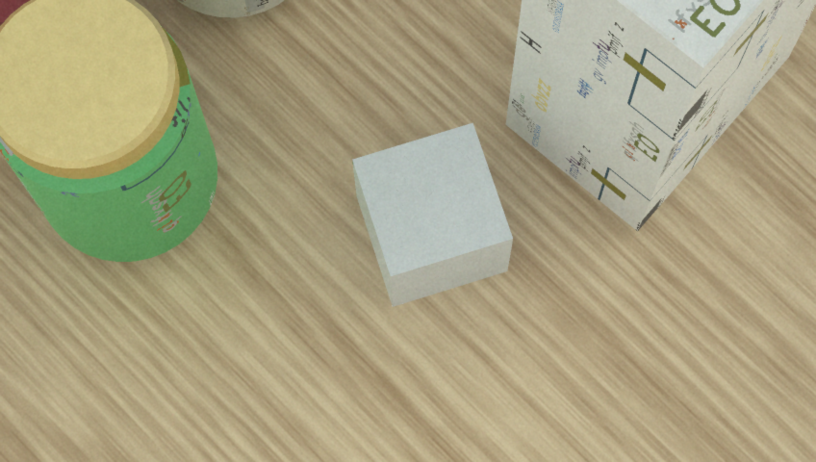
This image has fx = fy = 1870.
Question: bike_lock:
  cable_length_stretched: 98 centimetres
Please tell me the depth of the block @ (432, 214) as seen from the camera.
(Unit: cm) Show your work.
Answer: Physical size ≈ 4.9 cm
Endpoints: (368, 234), (497, 194)
Size in pixels = √((497 − 368)² + (234 − 194)²) = 135 px
Distance from the camera = focal length × physical size / size in pixels = 1870 × 4.9 / 135 = 67.9 cm
